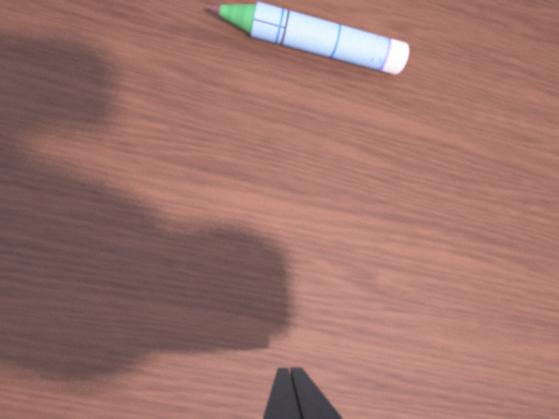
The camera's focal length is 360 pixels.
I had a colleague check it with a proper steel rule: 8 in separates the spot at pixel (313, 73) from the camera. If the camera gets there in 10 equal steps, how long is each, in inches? 0.8
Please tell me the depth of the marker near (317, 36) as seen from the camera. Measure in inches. 7.5
